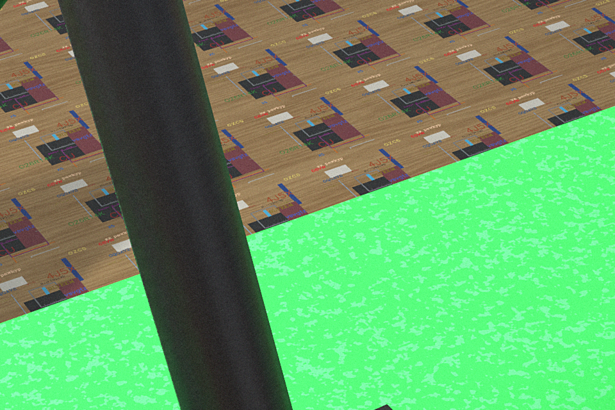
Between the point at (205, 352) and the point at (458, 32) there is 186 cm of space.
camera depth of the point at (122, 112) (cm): 78
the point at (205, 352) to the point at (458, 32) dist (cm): 186
